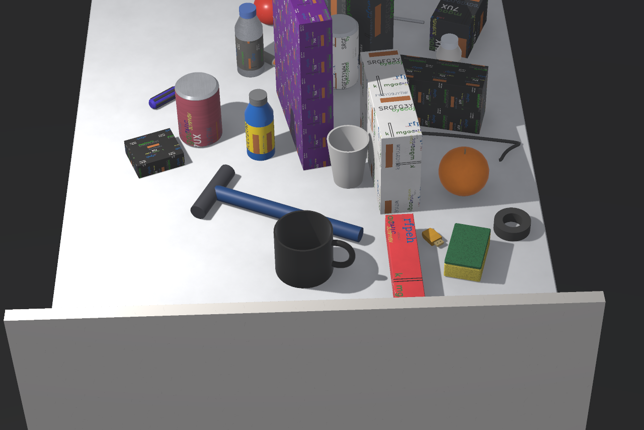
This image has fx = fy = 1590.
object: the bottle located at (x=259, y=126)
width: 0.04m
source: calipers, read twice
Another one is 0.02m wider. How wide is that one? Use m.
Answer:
0.06m.
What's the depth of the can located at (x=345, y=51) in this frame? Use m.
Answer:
2.31m.
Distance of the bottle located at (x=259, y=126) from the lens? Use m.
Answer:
2.21m.
